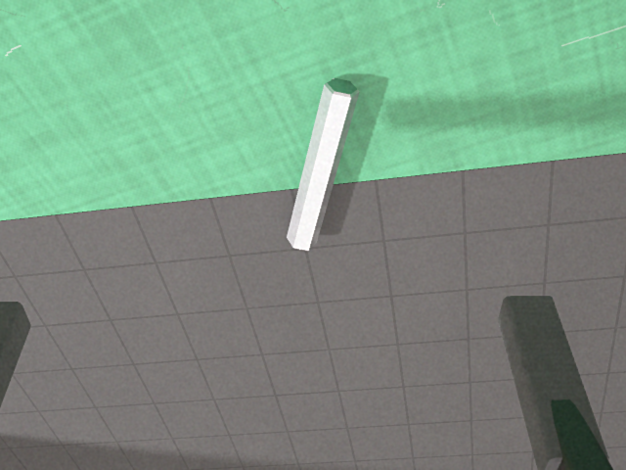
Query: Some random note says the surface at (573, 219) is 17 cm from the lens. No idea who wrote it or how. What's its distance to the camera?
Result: About 20.4 cm.
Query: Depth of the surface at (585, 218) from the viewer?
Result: Maybe 20.4 cm.
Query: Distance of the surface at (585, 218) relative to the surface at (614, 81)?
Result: I get 4.4 cm.
